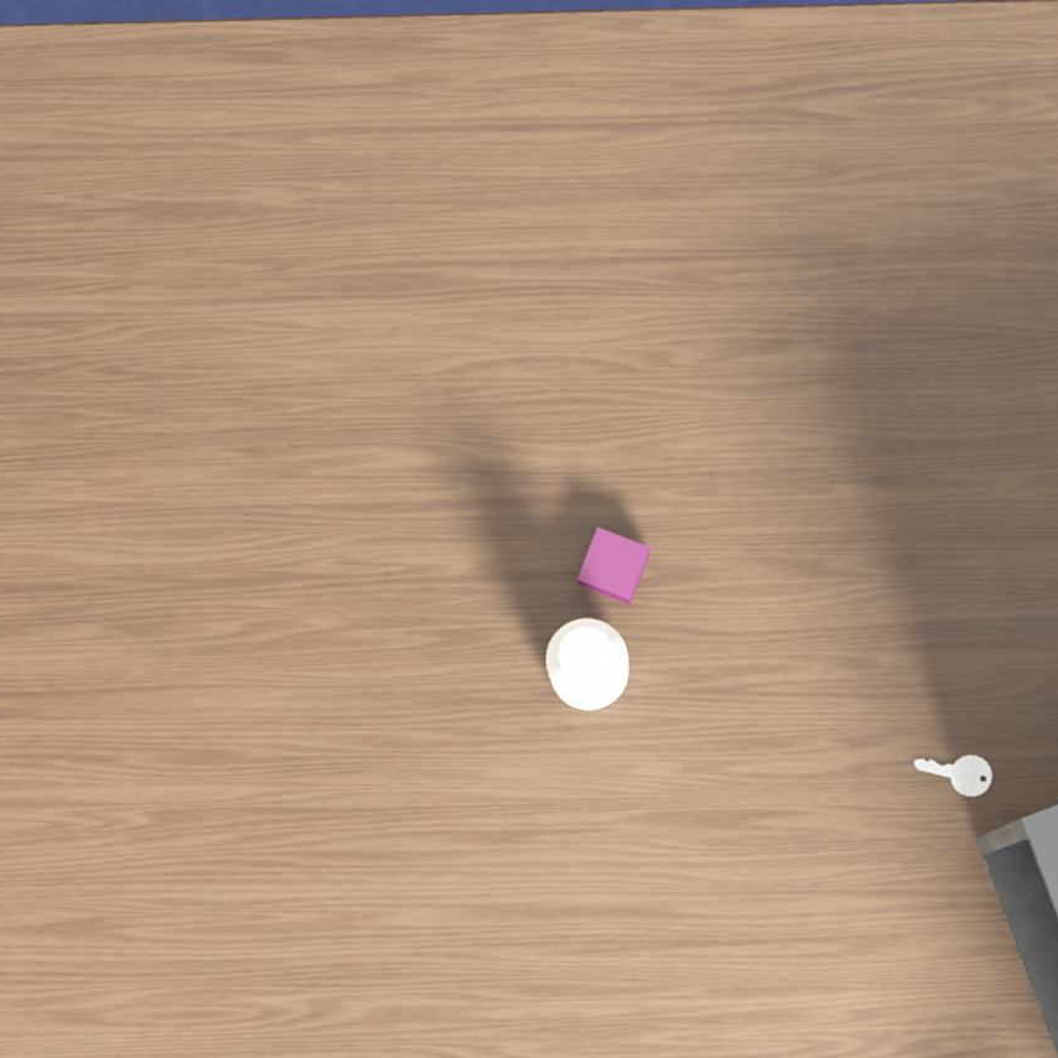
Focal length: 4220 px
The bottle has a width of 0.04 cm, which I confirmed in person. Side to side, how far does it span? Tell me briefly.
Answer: About 0.04 m, going by the photo. Is 0.04 cm a typo?
